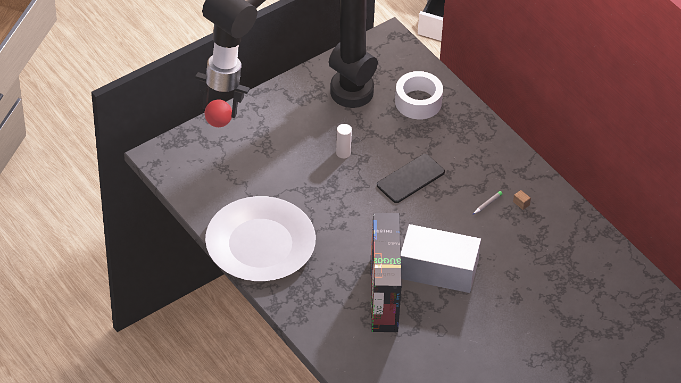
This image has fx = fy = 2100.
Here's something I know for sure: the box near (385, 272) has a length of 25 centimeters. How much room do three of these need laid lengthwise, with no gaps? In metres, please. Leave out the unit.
0.75
